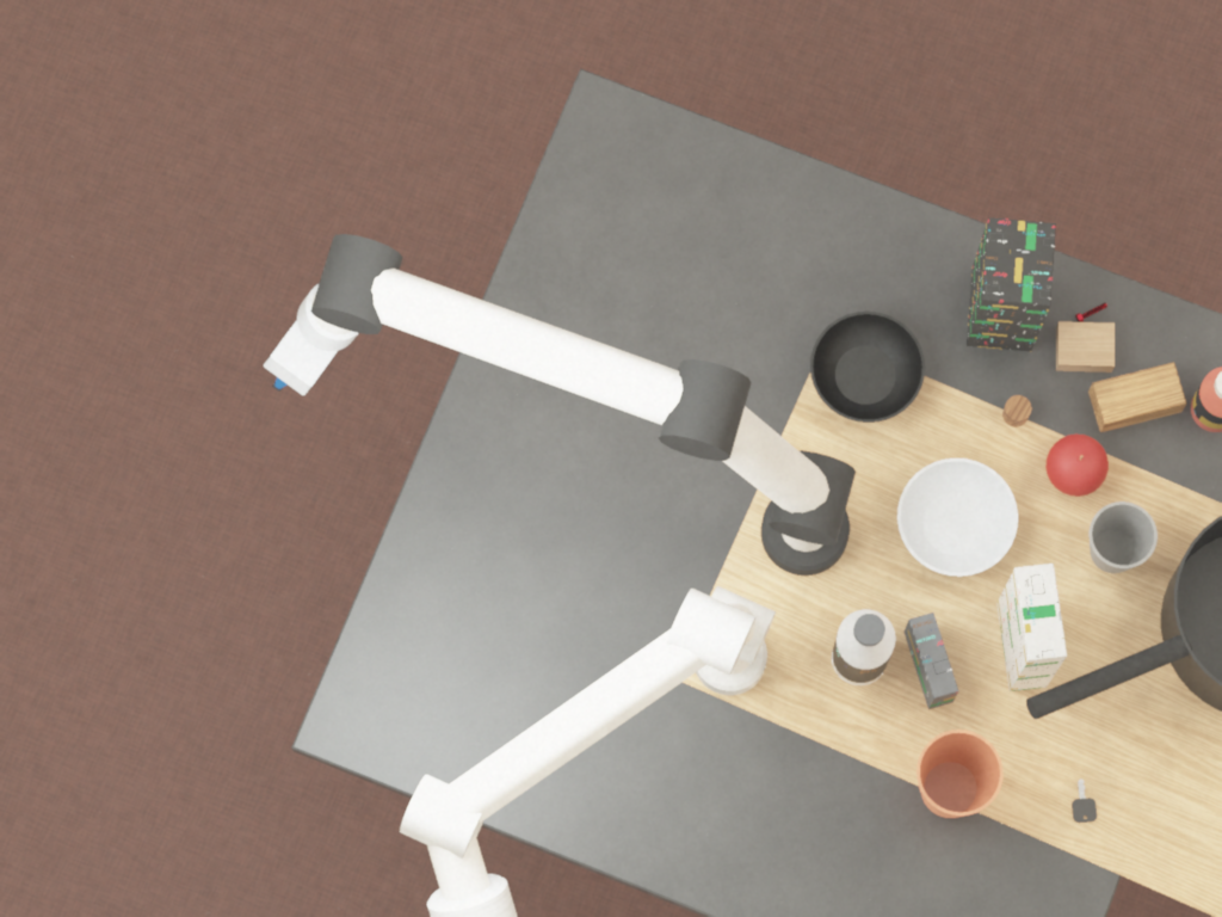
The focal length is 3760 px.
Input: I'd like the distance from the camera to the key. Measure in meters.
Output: 3.7m.
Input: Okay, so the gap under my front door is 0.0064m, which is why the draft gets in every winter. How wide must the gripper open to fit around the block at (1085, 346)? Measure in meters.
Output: 0.06m.
